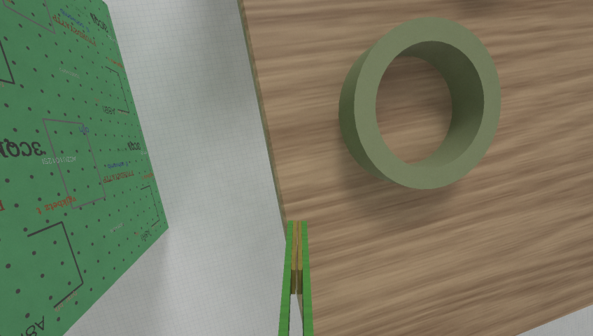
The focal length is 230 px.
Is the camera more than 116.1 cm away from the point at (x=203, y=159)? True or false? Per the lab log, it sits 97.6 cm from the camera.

False.

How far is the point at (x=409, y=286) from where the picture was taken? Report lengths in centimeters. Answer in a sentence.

The camera is 22.8 cm from the point at (x=409, y=286).

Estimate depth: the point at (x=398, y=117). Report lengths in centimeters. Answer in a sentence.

The camera is 20.7 cm from the point at (x=398, y=117).

